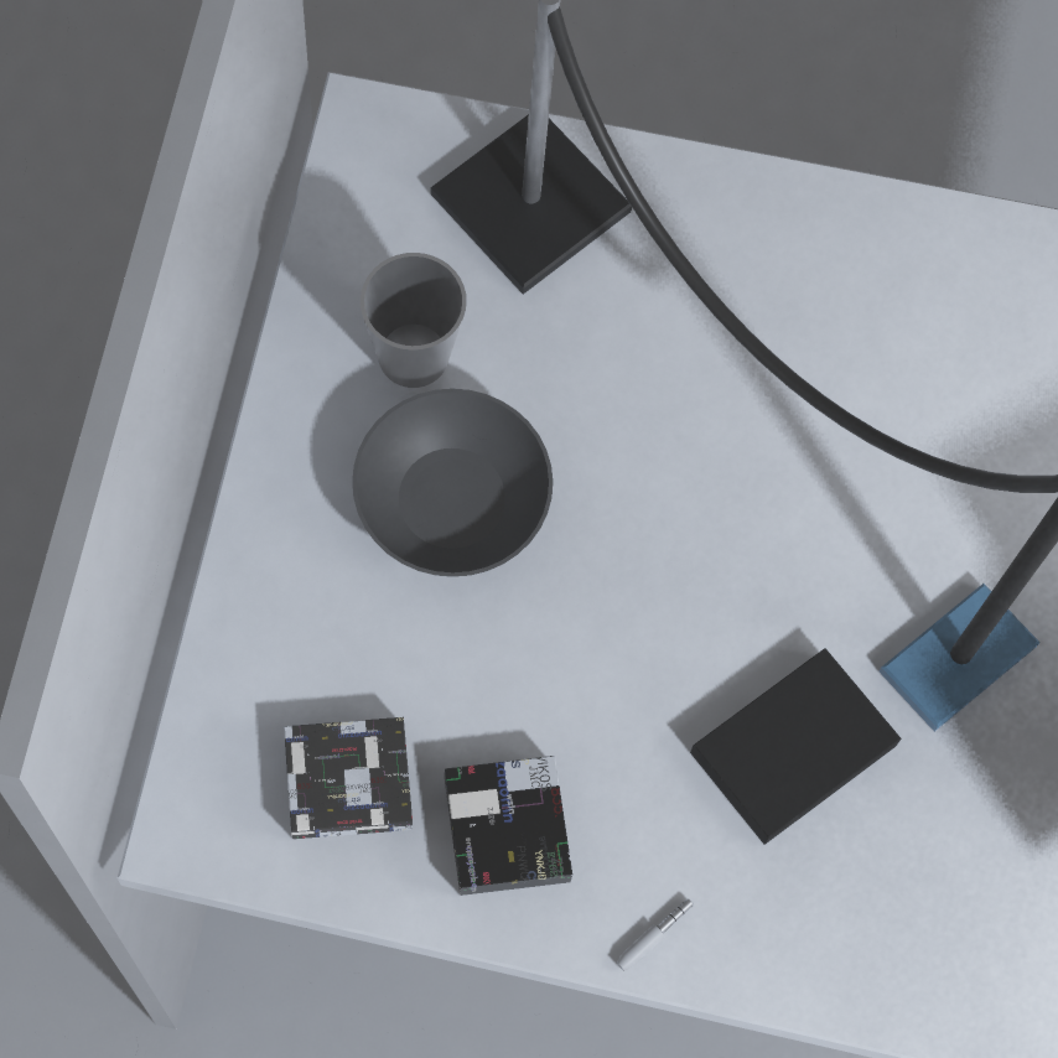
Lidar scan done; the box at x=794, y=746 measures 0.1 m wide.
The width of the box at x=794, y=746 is 0.1 m.
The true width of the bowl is 0.17 m.
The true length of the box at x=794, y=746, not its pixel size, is 0.15 m.
